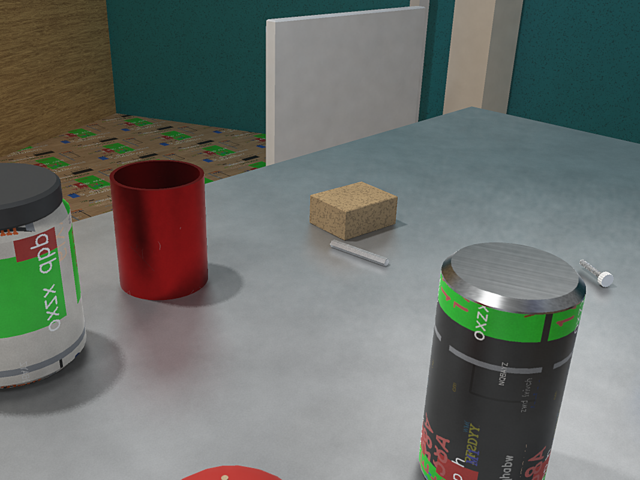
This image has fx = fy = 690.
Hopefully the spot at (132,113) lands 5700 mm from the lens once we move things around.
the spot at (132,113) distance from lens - 4505 mm
